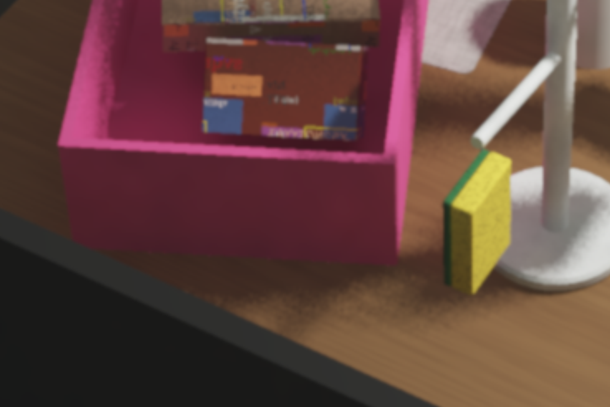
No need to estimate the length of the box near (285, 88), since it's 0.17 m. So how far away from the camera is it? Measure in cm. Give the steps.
Real size = 17.0 cm, as given
Edges: (204, 84), (364, 93)
Size in pixels = sqrt((364 - 204)**2 + (93 - 84)**2) = 160 px
Focal length ~ 2850 px
Distance = focal length * real size / size in pixels = 2850 * 17.0 / 160 = 302.8 cm
